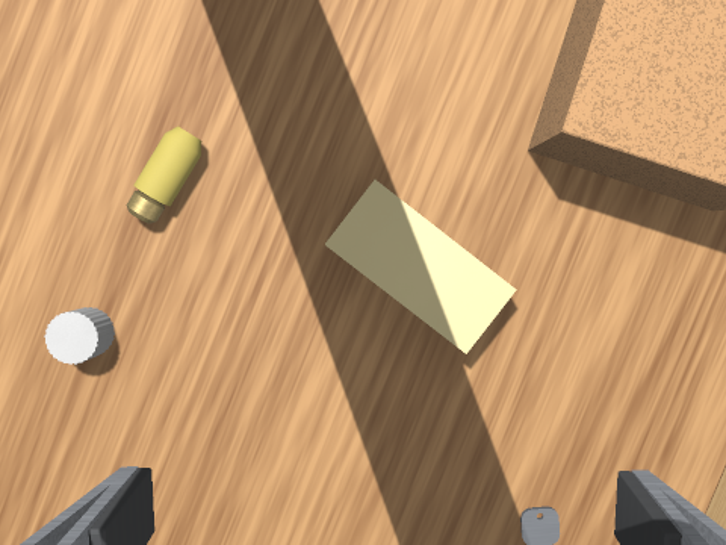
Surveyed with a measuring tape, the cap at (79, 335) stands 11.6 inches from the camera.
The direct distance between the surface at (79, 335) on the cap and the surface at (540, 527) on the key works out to 8.5 inches.
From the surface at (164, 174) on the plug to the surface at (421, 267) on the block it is 4.4 inches.
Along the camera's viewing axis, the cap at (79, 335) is 11.6 inches out.
